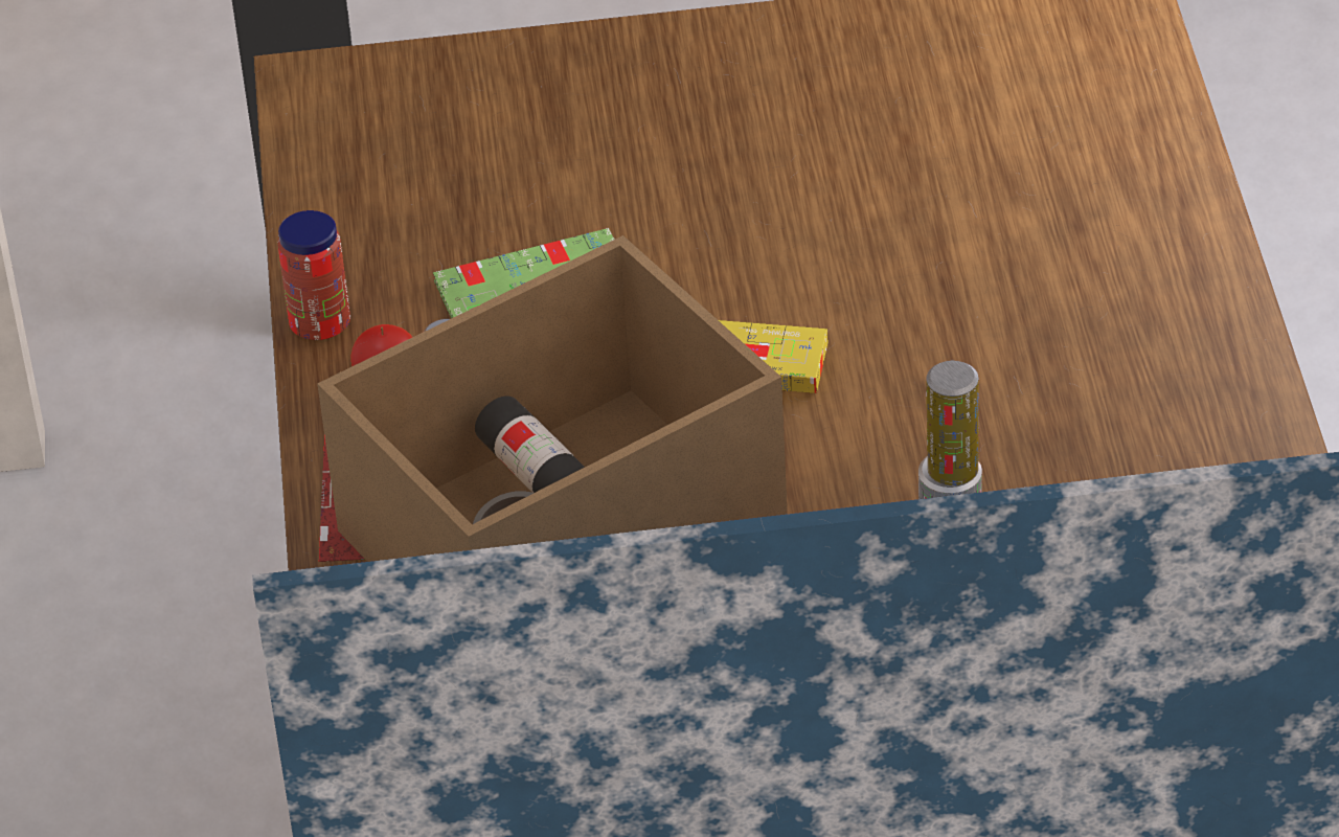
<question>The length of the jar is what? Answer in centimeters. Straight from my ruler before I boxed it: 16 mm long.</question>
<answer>That 16 mm doesn't fit this picture. I'd estimate 16cm.</answer>
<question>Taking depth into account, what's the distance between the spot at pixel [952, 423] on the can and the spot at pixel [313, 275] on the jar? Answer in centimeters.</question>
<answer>About 91cm</answer>
